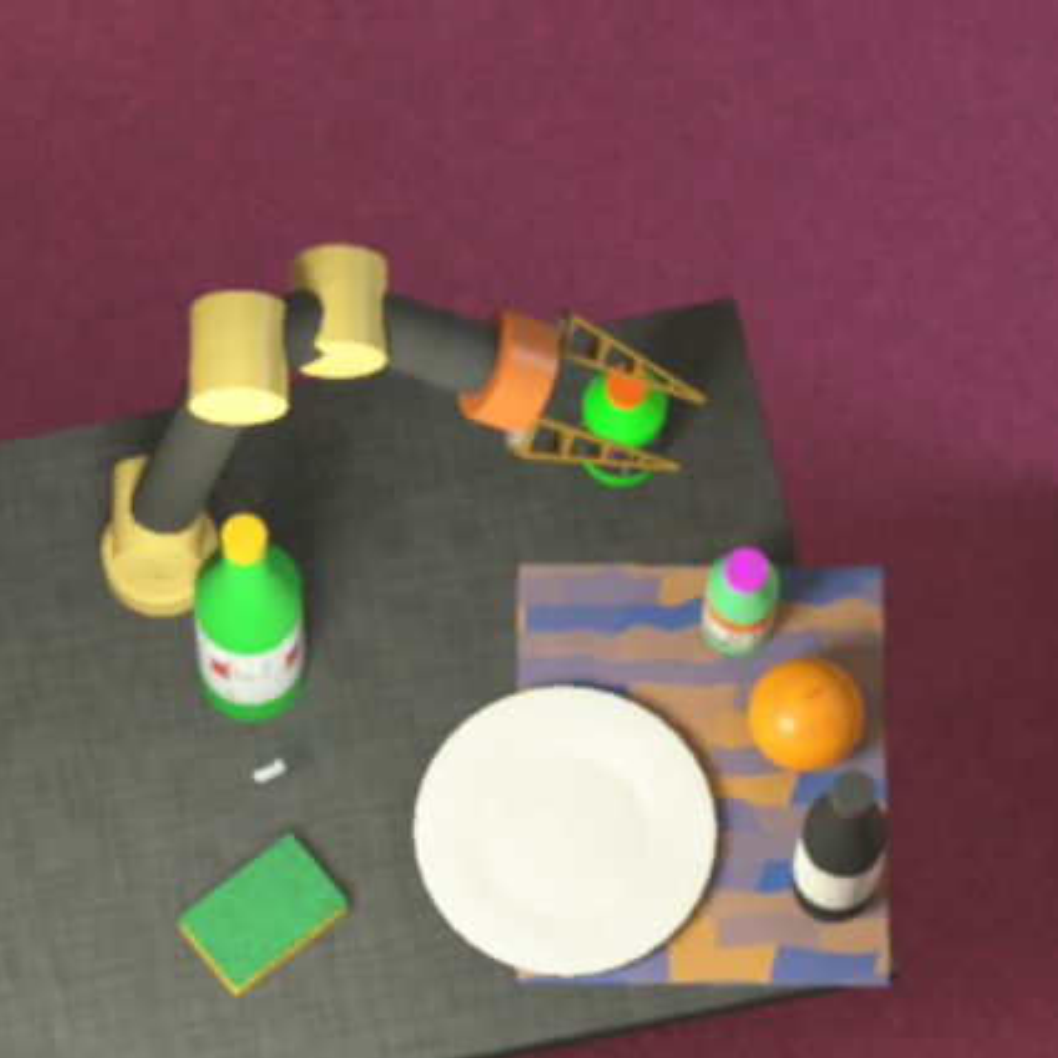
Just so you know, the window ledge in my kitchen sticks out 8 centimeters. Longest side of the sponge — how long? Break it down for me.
Depth ≈ 481.4 cm
Endpoints: (206, 958), (320, 870)
Apparent size = √((320 − 206)² + (958 − 870)²) = 144 px
Focal length ≈ 6680 px
True size = depth × apparent size ÷ focal length = 481.4 × 144 ÷ 6680 = 10.4 cm
